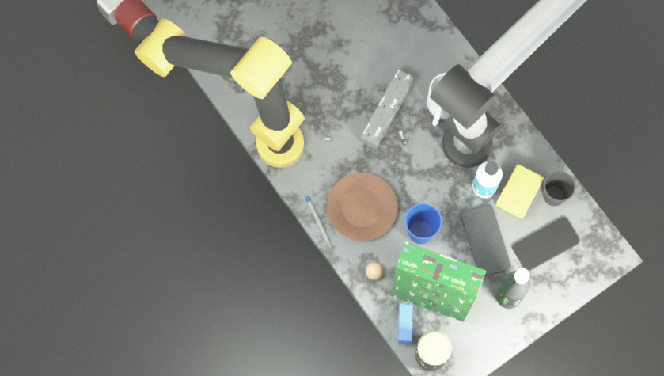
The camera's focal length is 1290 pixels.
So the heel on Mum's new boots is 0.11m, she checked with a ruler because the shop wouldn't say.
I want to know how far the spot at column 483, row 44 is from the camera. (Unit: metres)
4.08m
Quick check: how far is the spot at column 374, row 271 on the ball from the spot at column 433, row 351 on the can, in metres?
0.24m
